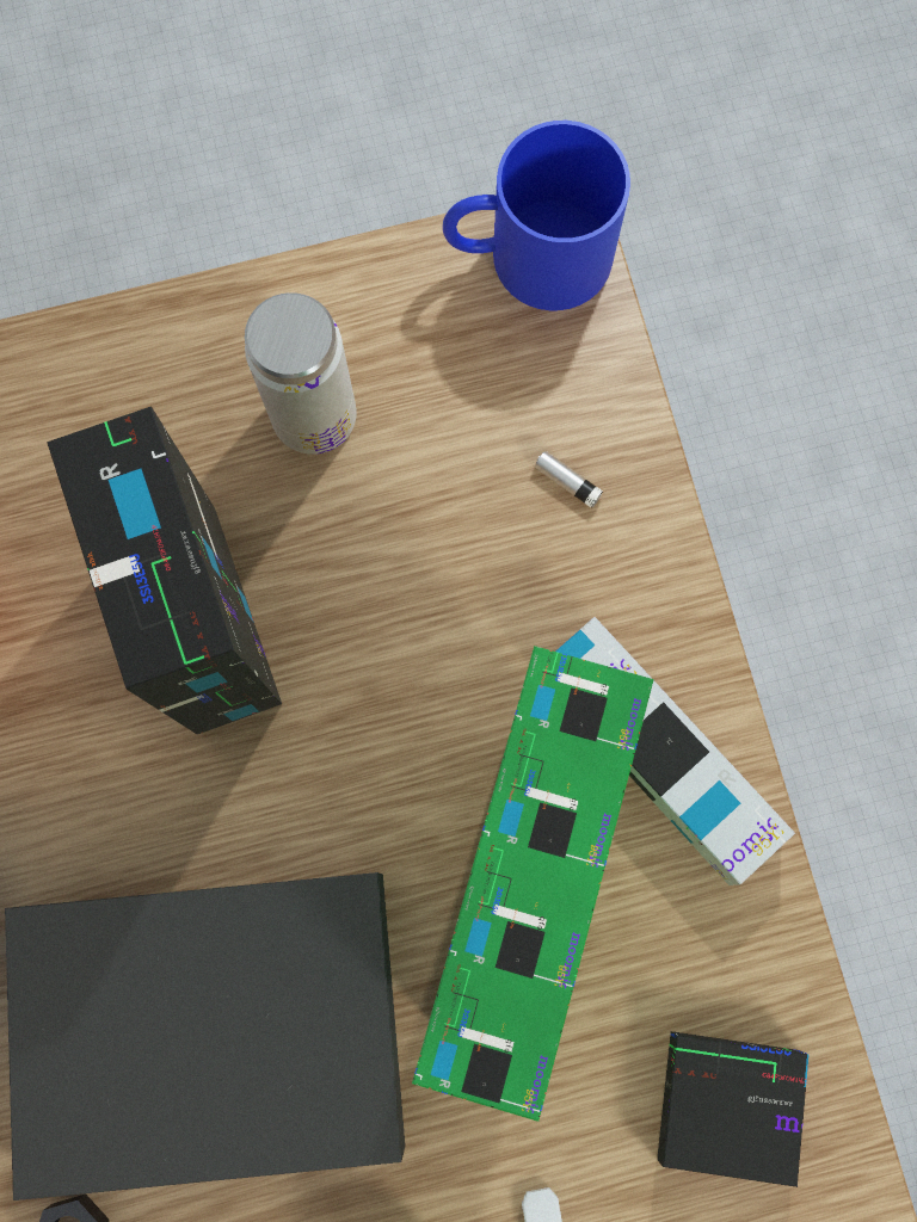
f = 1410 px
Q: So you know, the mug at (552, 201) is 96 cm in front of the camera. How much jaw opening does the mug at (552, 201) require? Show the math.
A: Depth = 96.0 cm (given)
Edges: (499, 166), (613, 259)
Apparent size = sqrt((613 - 499)**2 + (259 - 166)**2) = 147 px
Actual size = depth * apparent size / focal length = 96.0 * 147 / 1410 = 10.0 cm
